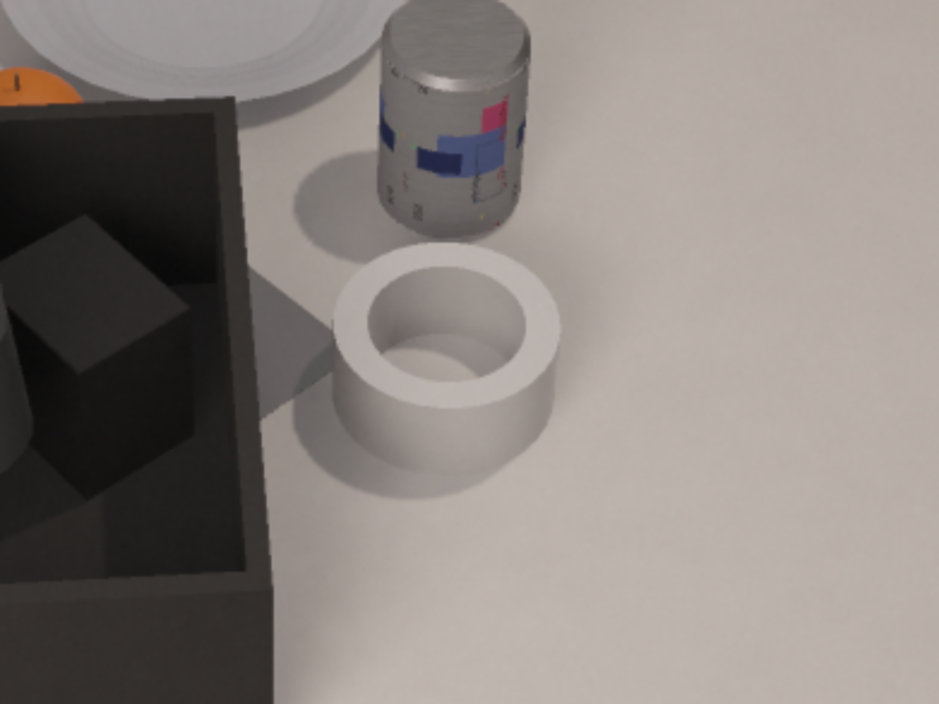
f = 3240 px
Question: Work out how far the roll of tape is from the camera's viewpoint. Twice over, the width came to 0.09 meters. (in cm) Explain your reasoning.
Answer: True size = 9.0 cm, as given
Endpoints: (332, 359), (555, 359)
Size in pixels = 555 − 332 = 223 px
Depth = focal length × true size ÷ size in pixels = 3240 × 9.0 ÷ 223 = 130.8 cm
